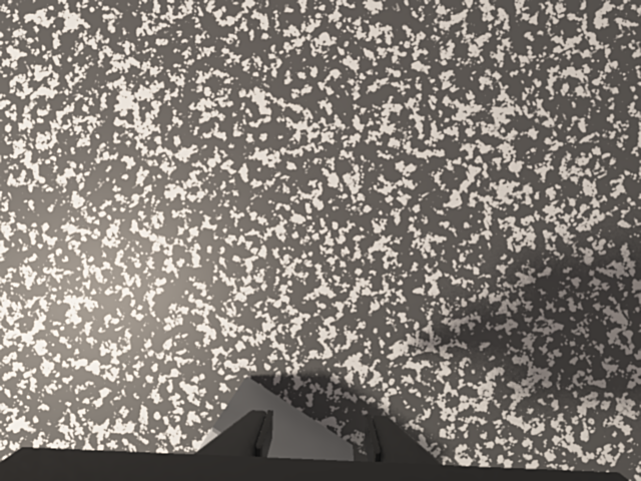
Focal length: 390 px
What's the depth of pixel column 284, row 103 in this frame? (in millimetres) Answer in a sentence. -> Pixel column 284, row 103 sits about 201 mm away.
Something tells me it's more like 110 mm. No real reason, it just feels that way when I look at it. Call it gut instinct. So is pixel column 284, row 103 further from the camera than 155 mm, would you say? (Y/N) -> Y
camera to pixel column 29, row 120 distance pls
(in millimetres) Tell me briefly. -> Roughly 207 mm from the viewpoint.
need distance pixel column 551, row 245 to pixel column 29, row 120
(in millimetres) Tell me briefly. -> approx 281 mm
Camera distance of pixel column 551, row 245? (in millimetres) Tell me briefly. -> Close to 195 mm.
